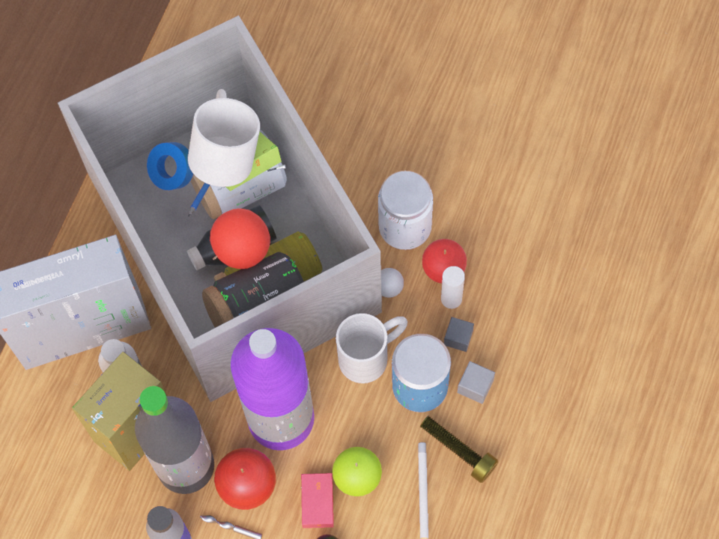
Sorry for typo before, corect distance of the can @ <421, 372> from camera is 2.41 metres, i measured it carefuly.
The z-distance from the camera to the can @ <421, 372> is 2.41 metres.
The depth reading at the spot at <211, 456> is 2.46 metres.
